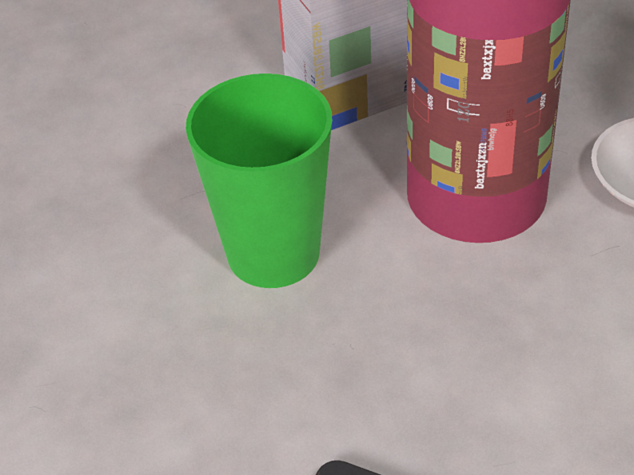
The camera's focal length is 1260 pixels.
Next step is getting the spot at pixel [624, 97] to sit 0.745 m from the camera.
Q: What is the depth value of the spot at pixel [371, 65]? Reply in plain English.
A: The distance from the camera to the spot at pixel [371, 65] is 0.821 m.
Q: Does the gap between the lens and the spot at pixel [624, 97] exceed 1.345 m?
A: no
